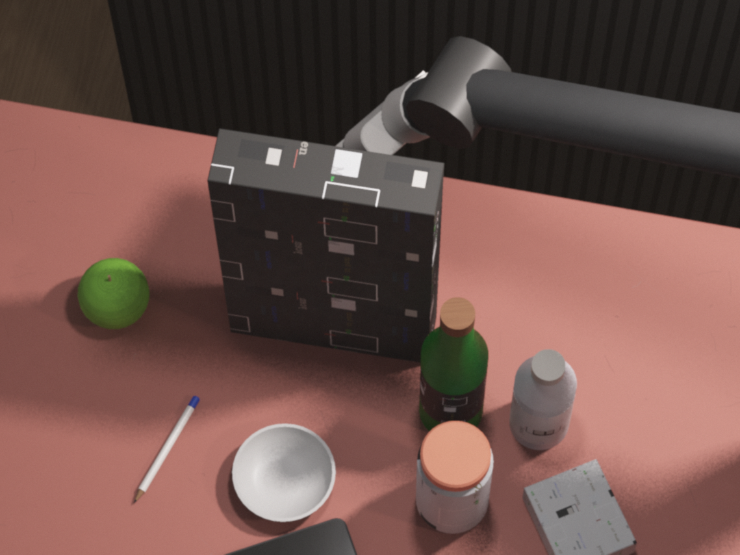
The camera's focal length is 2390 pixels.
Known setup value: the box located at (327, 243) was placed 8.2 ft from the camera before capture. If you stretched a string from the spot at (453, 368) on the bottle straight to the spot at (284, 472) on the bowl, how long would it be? Straight line: 0.9 ft.
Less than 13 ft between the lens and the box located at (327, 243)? yes
